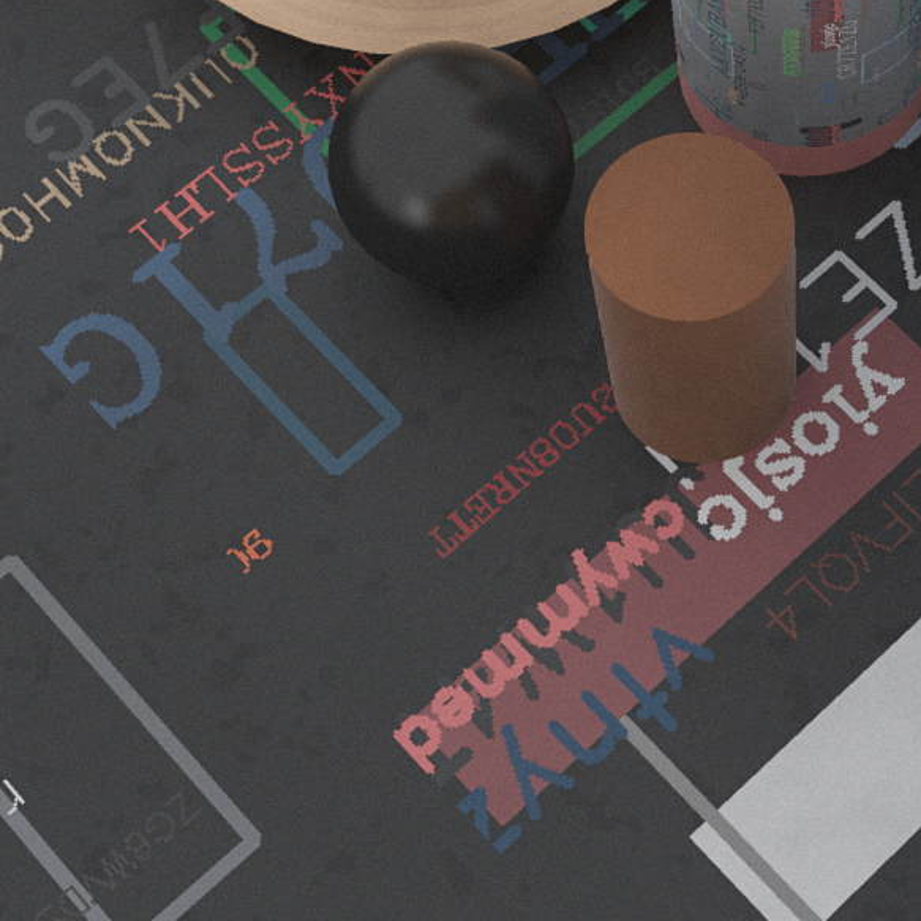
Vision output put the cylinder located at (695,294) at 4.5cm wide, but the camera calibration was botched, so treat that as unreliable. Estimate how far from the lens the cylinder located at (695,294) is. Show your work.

Actual span ≈ 4.2 cm
Edge pixels: (596, 300), (795, 295)
Span in pixels = √((795 - 596)² + (300 - 295)²) = 199 px
Focal length ≈ 2480 px
Distance = focal length · actual span / span in pixels = 2480 · 4.2 / 199 = 52.3 cm
